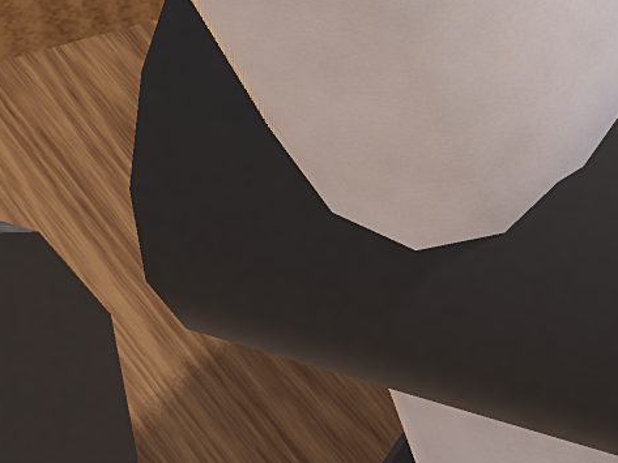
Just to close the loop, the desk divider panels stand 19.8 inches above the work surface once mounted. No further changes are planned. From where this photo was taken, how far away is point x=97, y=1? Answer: 44.4 inches.
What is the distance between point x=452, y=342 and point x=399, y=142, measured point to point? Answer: 2.3 inches.
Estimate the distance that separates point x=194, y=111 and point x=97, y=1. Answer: 12.1 inches.
